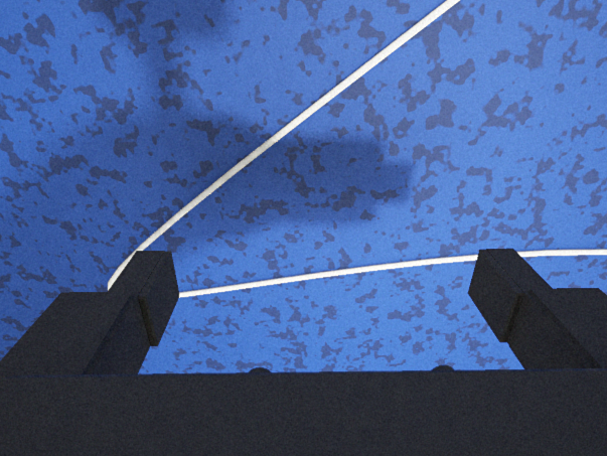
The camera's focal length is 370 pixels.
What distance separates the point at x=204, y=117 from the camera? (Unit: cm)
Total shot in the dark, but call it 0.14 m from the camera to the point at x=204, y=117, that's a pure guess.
18.8 centimeters
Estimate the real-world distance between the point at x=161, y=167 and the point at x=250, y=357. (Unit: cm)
15.9 centimeters
